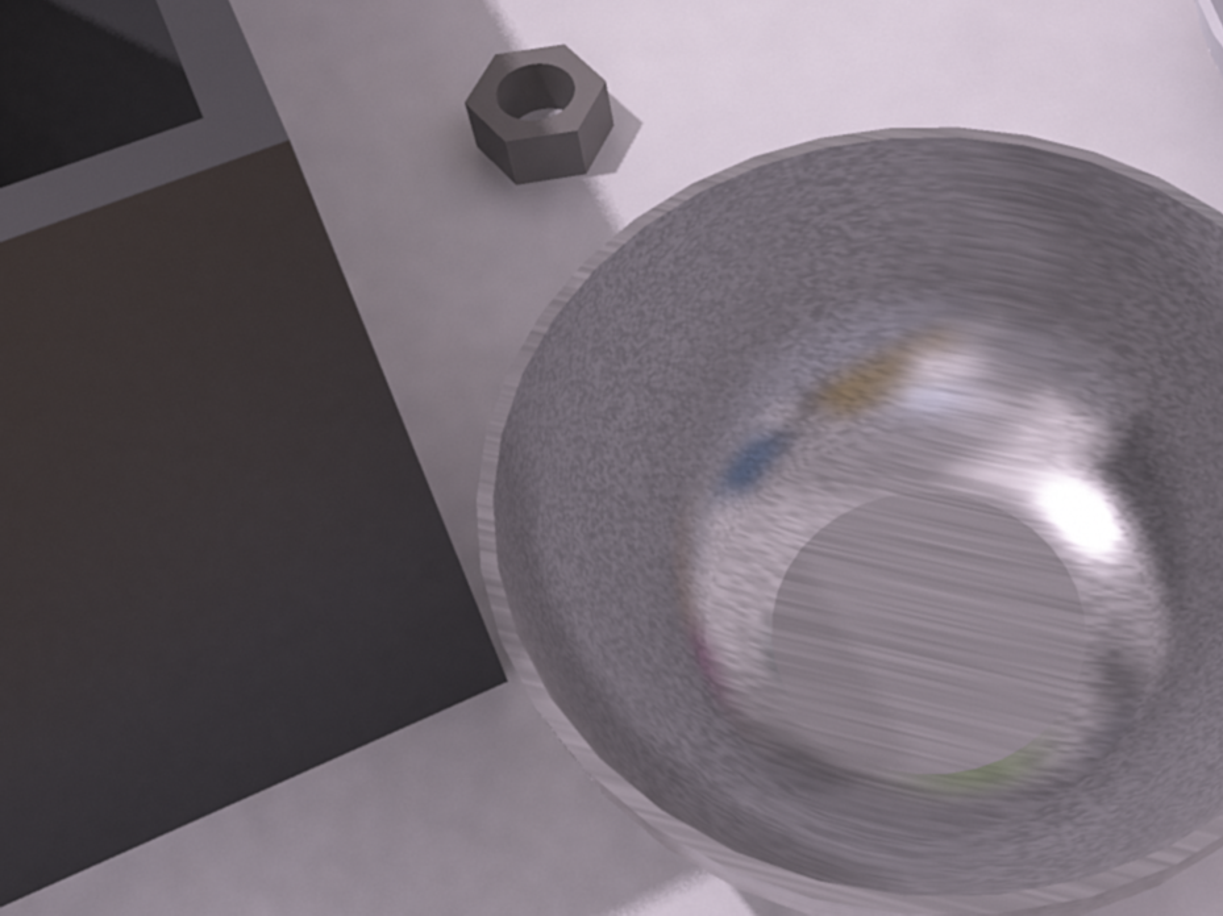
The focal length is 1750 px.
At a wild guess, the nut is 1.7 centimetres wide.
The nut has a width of 3.6 centimetres.
